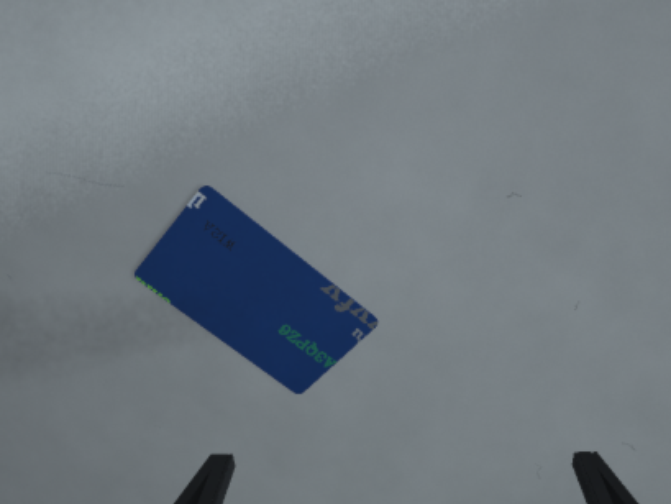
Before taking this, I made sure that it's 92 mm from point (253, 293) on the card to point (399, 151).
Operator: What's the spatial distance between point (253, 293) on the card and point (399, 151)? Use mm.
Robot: 92 mm
